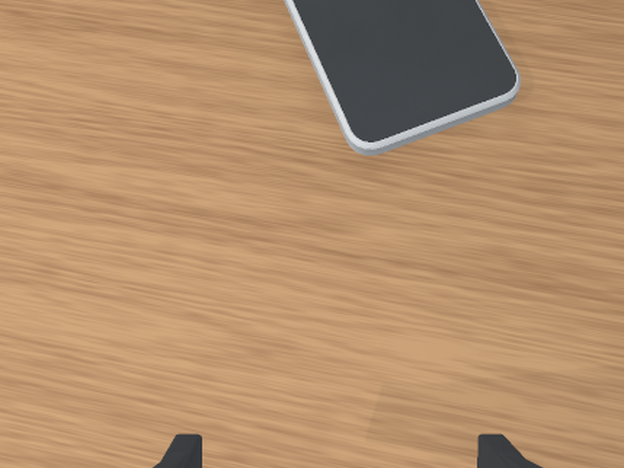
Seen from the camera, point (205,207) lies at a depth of 0.231 metres.
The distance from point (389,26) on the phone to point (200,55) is 0.076 metres.
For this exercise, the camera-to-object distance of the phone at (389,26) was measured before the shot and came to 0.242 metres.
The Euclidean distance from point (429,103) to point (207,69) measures 0.09 metres.
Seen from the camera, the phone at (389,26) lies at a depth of 0.242 metres.
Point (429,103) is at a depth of 0.229 metres.
